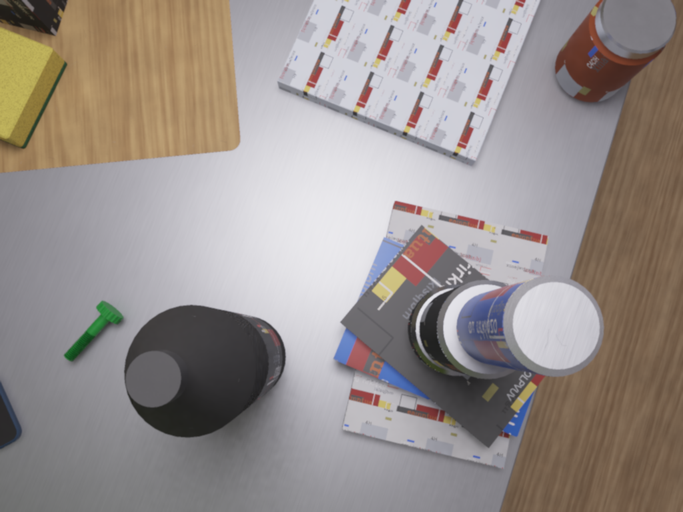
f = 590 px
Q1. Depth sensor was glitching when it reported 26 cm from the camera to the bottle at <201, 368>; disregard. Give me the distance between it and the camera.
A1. 35.2 cm

